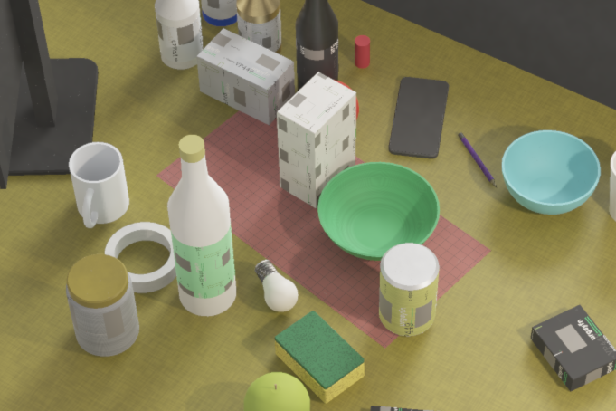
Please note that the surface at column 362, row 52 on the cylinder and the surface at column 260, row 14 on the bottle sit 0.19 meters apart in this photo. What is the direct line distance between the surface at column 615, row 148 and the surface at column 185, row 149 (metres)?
Straight line: 0.82 meters.
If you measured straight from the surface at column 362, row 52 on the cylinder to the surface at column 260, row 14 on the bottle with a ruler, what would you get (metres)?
You said it's 0.19 meters.
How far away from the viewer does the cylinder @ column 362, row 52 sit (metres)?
The depth is 2.85 meters.
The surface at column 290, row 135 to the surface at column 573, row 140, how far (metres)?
I get 0.47 meters.
